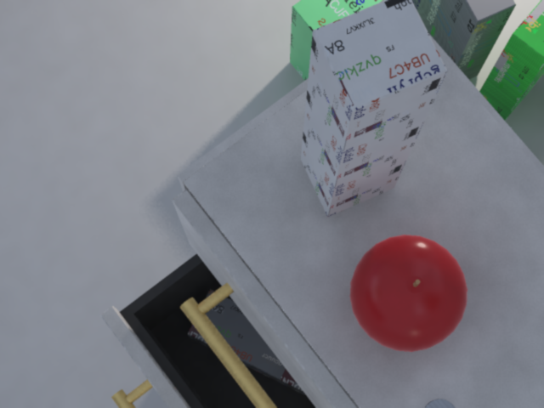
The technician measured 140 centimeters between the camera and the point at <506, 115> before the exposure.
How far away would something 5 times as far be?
700 centimeters
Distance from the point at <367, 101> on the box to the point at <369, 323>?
22.4 centimeters
